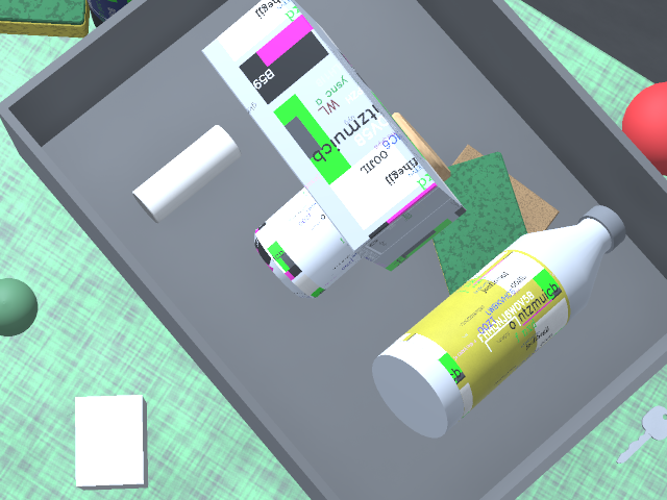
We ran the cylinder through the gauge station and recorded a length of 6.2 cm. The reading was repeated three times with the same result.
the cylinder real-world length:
6.2 cm.
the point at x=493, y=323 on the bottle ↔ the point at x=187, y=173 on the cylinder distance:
20.3 cm.
